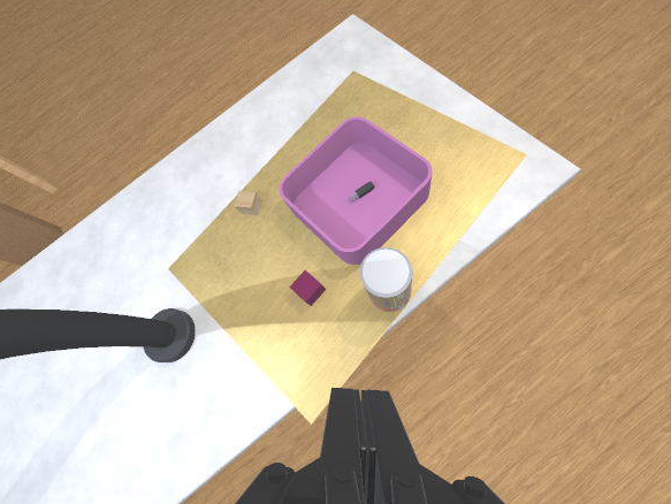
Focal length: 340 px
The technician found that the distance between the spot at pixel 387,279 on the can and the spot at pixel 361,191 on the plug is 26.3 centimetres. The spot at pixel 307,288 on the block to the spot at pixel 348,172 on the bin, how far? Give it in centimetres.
approx. 28.5 centimetres
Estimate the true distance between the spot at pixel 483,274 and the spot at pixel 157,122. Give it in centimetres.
approx. 225.7 centimetres
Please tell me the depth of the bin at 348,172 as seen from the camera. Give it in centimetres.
approx. 75.3 centimetres
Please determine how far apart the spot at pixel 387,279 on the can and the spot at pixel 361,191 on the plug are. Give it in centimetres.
26.3 centimetres
